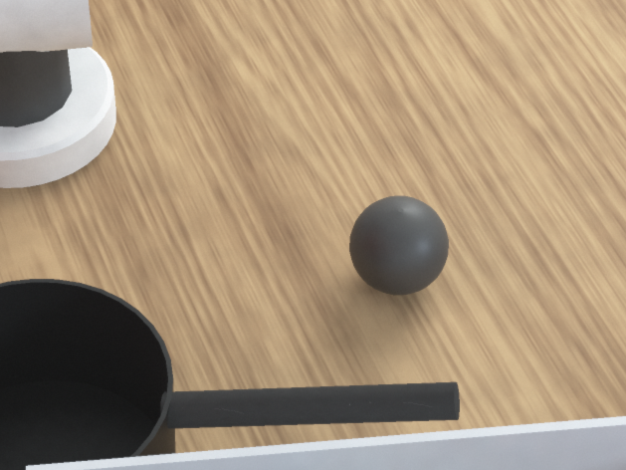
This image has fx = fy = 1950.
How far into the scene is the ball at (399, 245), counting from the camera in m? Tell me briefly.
Its depth is about 1.273 m.
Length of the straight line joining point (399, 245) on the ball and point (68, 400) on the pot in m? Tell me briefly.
0.236 m
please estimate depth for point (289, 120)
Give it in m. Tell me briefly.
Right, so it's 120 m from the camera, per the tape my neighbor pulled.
About 1.44 m, going by the photo. Is 120 m a typo?
